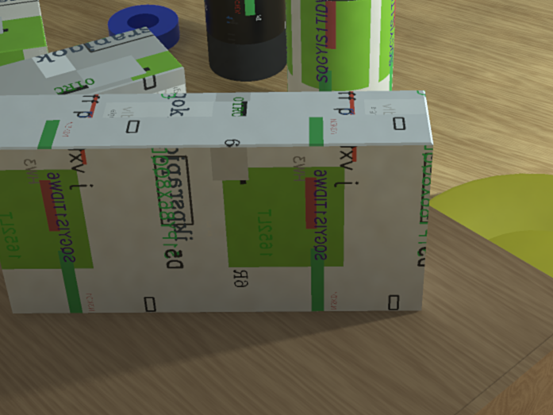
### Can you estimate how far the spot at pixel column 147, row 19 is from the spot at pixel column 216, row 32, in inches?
approx. 4.9 inches

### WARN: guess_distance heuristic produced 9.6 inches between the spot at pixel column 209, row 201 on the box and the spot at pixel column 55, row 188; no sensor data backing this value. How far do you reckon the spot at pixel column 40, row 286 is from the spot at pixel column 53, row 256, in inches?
approx. 0.8 inches

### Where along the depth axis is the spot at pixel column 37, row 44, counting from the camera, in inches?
approx. 30 inches

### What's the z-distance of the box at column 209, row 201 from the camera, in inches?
approx. 17.9 inches

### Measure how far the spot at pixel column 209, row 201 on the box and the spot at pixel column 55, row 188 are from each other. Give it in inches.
approx. 2.5 inches

